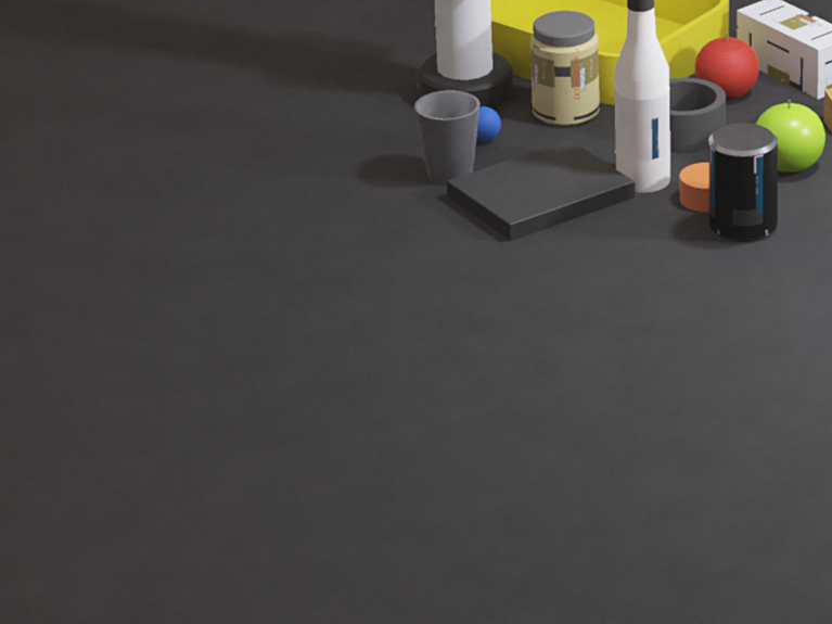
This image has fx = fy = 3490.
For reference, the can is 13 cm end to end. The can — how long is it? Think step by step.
True span ≈ 13.0 cm, as given
No estimate is needed, so the answer is 13.0 cm.
